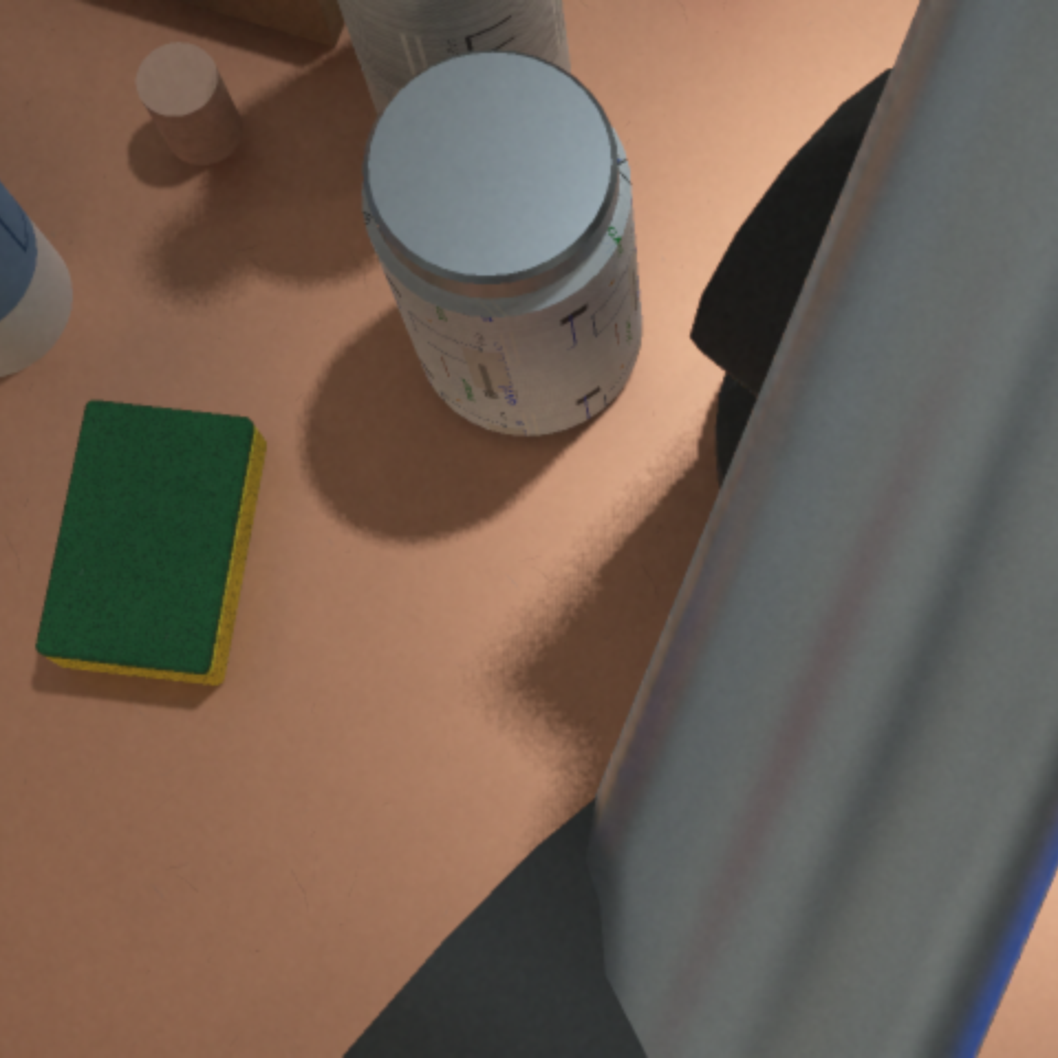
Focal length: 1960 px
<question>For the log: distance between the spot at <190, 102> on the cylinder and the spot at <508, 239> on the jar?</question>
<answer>0.189 metres</answer>
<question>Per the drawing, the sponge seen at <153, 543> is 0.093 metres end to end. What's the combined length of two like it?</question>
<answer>0.186 metres</answer>
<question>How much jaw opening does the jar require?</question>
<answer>0.078 metres</answer>
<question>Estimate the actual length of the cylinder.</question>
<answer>0.046 metres</answer>
